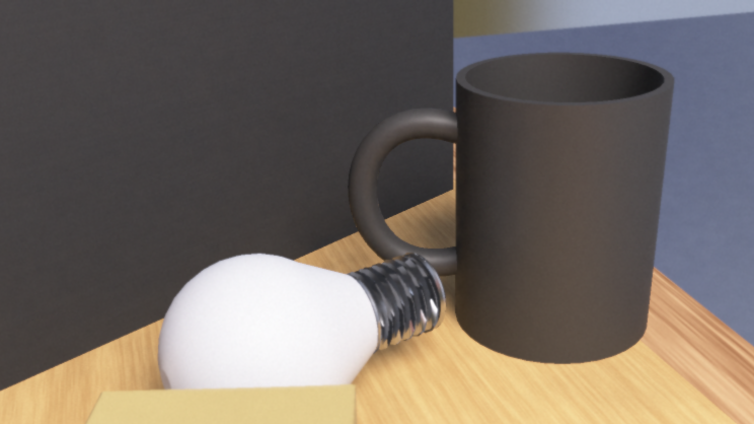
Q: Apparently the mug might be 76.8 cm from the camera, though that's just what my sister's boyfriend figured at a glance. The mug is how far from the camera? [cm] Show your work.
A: Physical span ≈ 10.1 cm
Opposite edges: (347, 183), (658, 218)
Span in pixels = √((658 − 347)² + (218 − 183)²) = 313 px
Focal length ≈ 850 px
Depth = focal length × physical span ÷ span in pixels = 850 × 10.1 ÷ 313 = 27.4 cm
